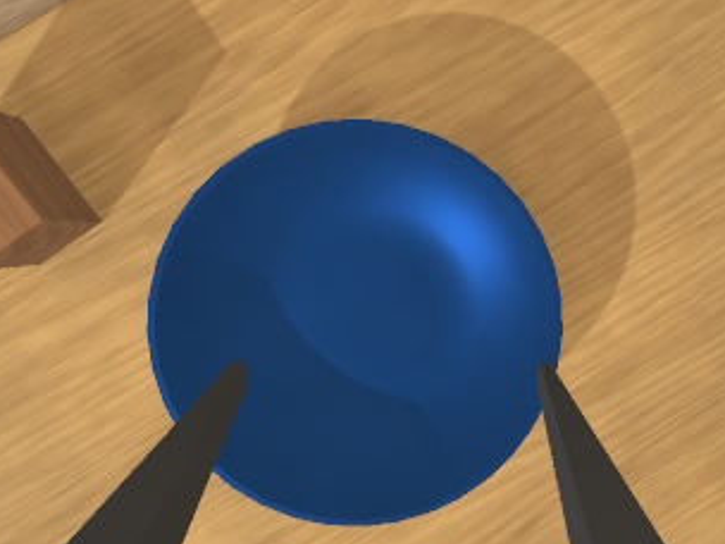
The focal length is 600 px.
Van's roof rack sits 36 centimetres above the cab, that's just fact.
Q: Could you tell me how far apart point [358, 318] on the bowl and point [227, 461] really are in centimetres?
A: 8.6 centimetres
